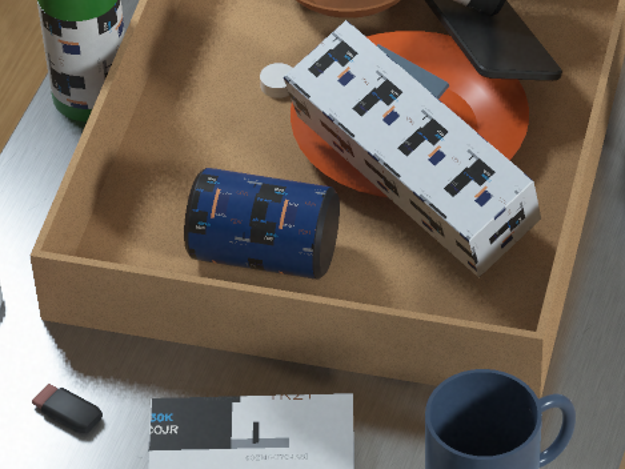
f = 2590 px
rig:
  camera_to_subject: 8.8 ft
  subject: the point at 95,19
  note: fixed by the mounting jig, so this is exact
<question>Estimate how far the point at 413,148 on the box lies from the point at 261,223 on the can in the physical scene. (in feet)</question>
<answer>0.6 ft</answer>
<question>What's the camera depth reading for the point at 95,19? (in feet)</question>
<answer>8.8 ft</answer>
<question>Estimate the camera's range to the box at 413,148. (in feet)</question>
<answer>8.4 ft</answer>
